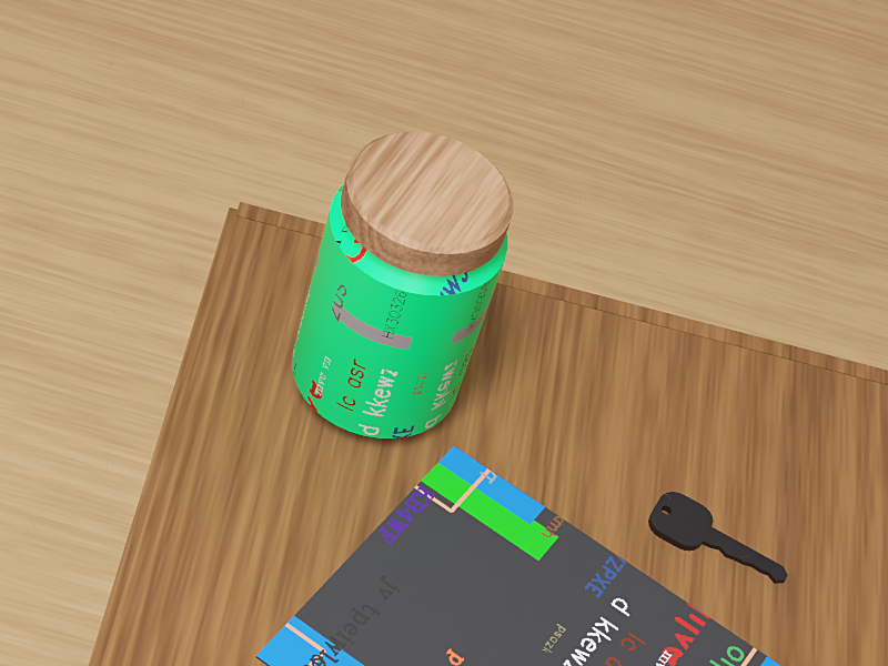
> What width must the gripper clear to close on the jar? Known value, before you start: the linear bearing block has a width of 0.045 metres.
0.062 metres
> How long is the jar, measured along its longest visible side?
0.115 metres
